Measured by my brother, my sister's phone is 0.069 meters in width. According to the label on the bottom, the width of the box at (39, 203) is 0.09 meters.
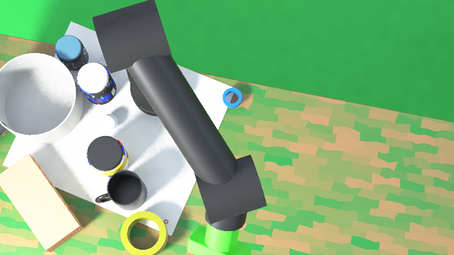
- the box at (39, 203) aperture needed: 0.09 meters
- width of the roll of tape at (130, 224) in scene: 0.1 meters
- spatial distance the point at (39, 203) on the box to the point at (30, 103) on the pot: 0.24 meters
